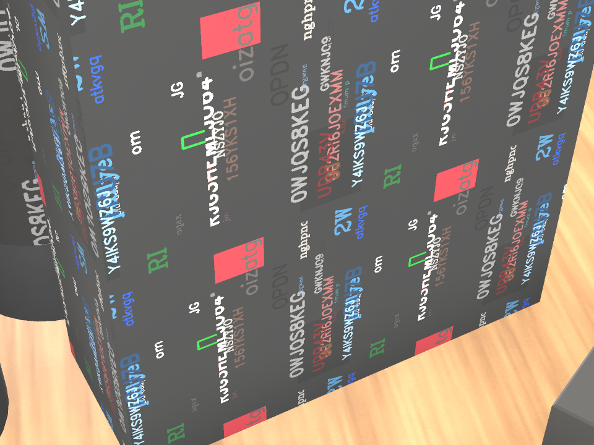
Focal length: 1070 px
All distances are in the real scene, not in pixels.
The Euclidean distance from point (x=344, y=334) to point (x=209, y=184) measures 10cm.
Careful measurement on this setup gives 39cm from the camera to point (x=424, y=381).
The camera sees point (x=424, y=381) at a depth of 39cm.
